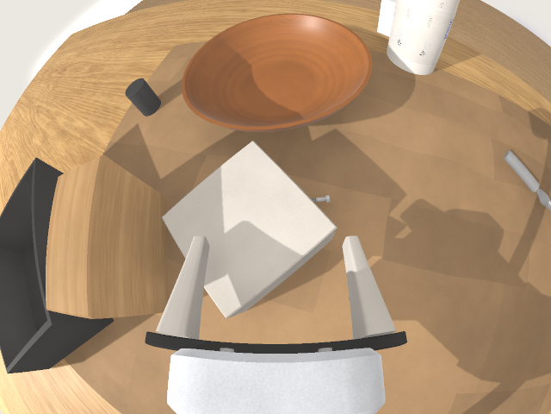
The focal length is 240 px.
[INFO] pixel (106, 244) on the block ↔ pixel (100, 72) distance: 40.9 cm
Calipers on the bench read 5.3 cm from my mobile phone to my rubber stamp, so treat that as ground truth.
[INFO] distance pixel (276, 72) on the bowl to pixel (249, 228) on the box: 16.8 cm
